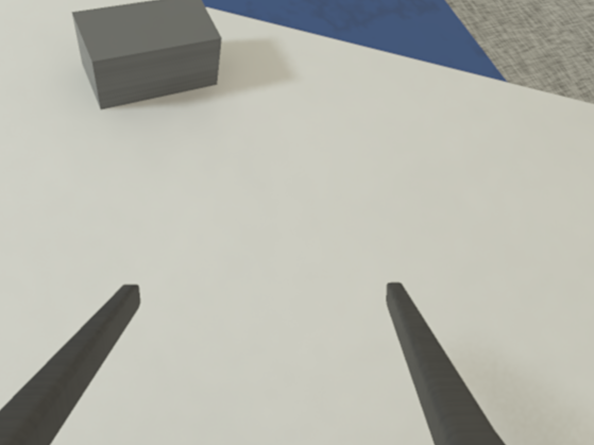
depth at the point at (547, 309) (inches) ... 10.5
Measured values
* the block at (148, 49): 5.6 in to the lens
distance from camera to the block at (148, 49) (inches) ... 5.6
